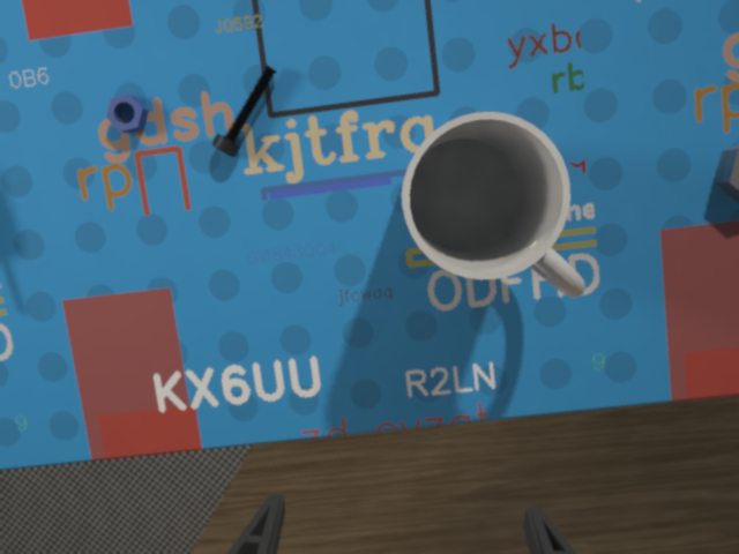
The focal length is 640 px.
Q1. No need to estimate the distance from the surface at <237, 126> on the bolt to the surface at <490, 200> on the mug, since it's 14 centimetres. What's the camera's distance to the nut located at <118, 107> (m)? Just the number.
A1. 0.343

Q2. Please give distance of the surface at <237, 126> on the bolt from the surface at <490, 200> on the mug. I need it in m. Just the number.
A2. 0.14

